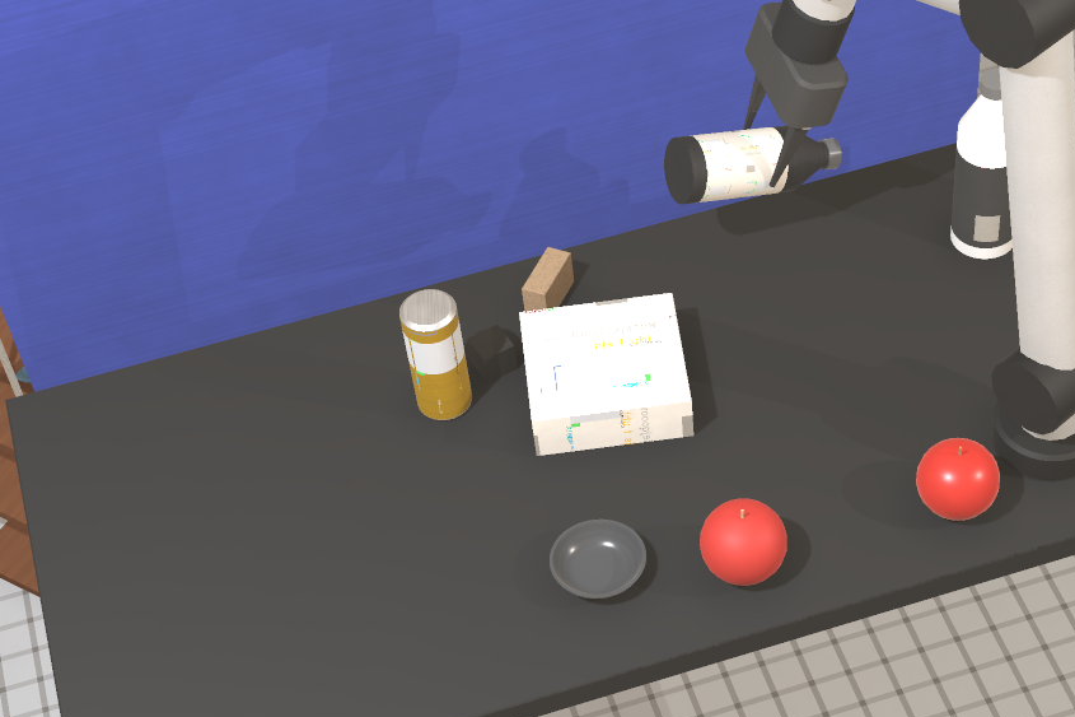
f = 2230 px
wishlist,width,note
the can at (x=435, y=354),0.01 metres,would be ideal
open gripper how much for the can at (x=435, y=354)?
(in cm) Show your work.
Distance from the camera ≈ 207.7 cm
Opposite edges: (408, 360), (463, 349)
Apparent size = √((463 - 408)² + (360 - 349)²) = 56 px
Actual size = distance from the camera · apparent size / focal length = 207.7 · 56 / 2230 = 5.2 cm
